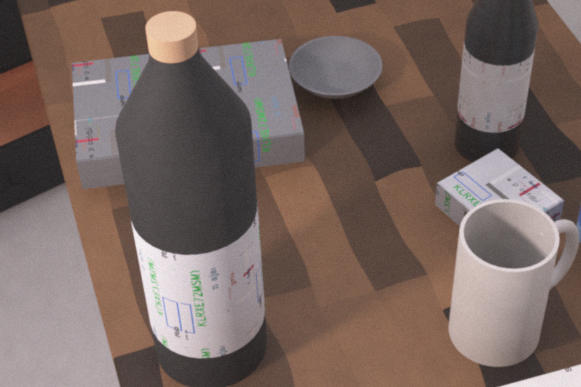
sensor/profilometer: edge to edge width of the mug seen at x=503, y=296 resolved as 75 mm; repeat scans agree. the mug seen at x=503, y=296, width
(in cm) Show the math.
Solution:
Actual size: about 7.5 cm, as given
No estimate is needed, so the answer is 7.5 cm.
